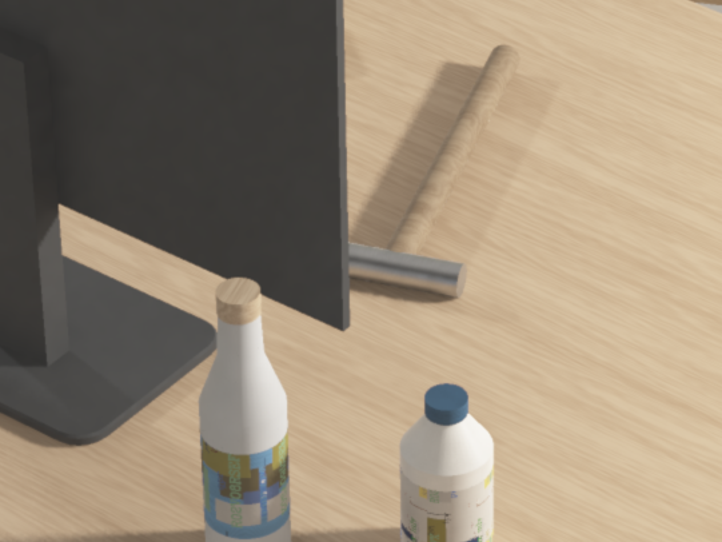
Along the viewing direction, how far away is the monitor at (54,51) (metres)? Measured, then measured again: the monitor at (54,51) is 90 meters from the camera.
90 meters can't be right. It looks like about 2.77 meters.
